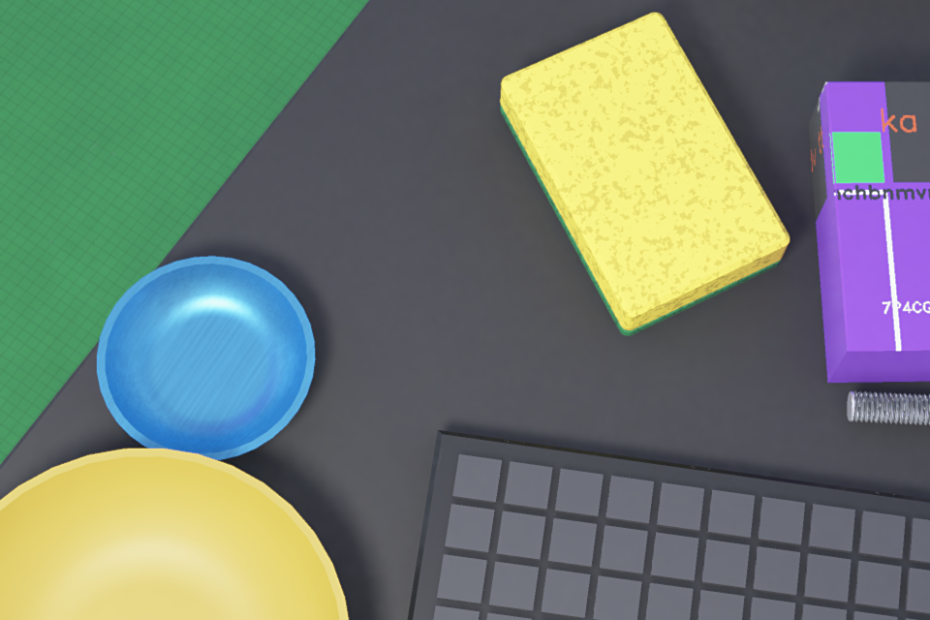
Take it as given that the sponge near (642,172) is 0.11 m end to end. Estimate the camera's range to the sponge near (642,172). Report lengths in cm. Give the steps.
Actual span ~ 11.0 cm (your figure)
Opposite edges: (576, 47), (711, 296)
Span in the image = sqrt((711 - 576)**2 + (296 - 47)**2) = 283 px
Focal length ~ 2010 px
Distance from the camera = focal length * actual span / span in the image = 2010 * 11.0 / 283 = 78.1 cm
